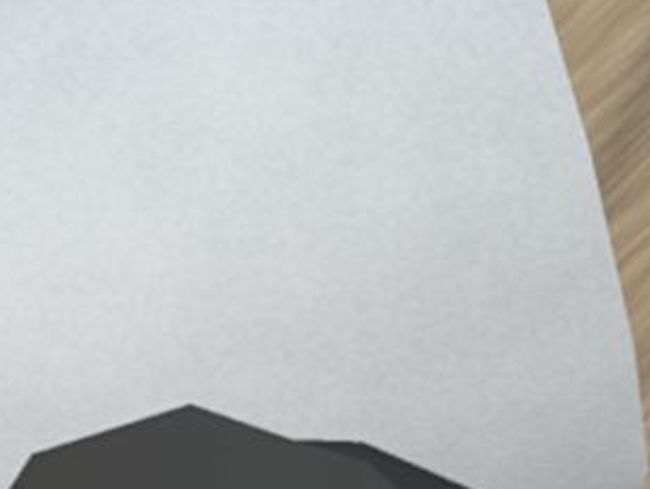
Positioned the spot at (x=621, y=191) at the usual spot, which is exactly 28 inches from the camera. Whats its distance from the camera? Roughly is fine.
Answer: 28 inches
